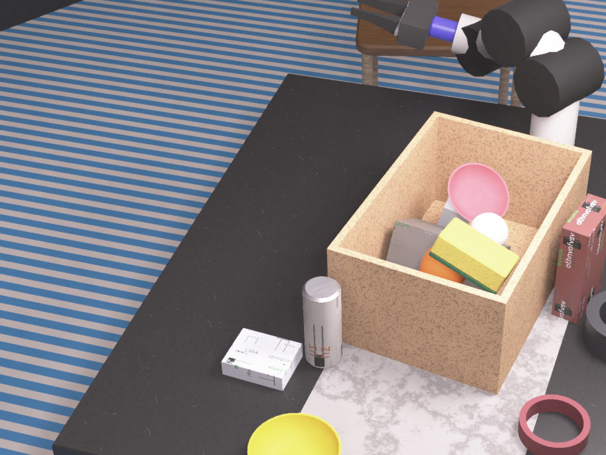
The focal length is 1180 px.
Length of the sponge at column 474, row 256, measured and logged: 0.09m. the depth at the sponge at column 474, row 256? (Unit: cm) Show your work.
Actual span = 9.0 cm (from the question)
Opposite edges: (440, 234), (507, 277)
Apparent span = sqrt((507 - 440)**2 + (277 - 234)**2) = 80 px
Distance from the camera = focal length * actual span / apparent span = 1180 * 9.0 / 80 = 132.8 cm
